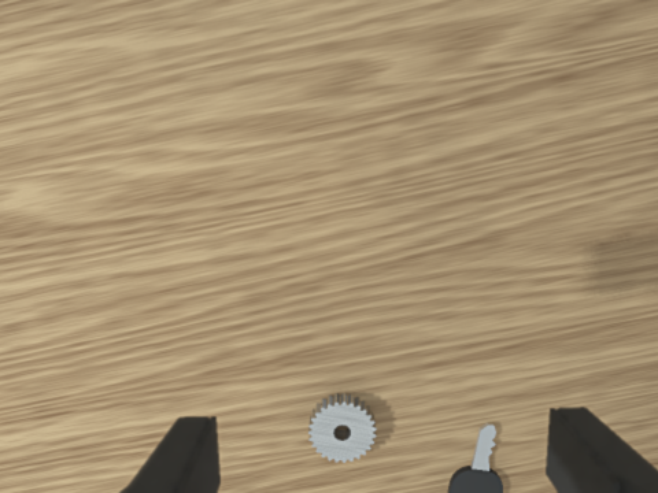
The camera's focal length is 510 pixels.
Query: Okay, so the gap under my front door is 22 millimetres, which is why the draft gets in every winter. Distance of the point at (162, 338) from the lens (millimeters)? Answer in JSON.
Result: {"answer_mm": 210}
